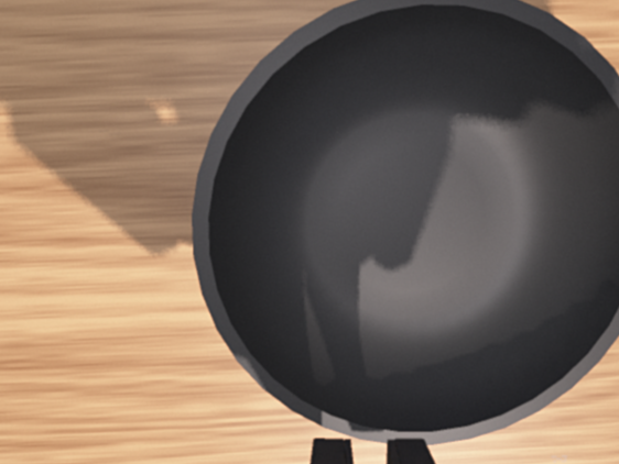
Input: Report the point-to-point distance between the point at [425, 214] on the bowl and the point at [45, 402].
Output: ~0.098 m.
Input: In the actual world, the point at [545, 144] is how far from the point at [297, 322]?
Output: ~0.063 m.
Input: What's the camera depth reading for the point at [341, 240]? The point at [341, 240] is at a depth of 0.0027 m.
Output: 0.0027 m can't be right. It looks like about 0.117 m.
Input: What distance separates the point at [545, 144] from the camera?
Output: ~0.11 m.
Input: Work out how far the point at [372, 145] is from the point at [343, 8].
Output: ~0.03 m.
